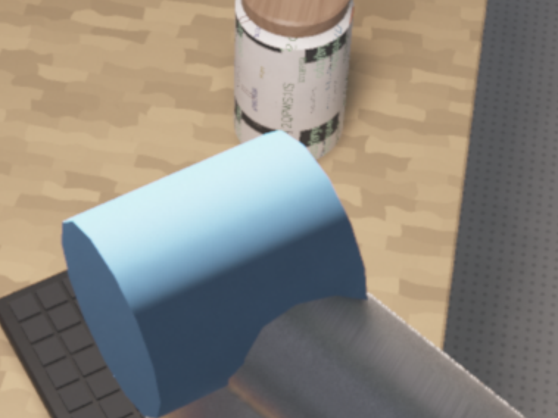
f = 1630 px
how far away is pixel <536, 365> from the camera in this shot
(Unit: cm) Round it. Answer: 179
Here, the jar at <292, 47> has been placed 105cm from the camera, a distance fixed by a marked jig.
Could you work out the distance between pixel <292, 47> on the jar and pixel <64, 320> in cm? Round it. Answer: 23
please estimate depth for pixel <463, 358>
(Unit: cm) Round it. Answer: 180
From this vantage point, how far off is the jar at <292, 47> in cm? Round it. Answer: 105
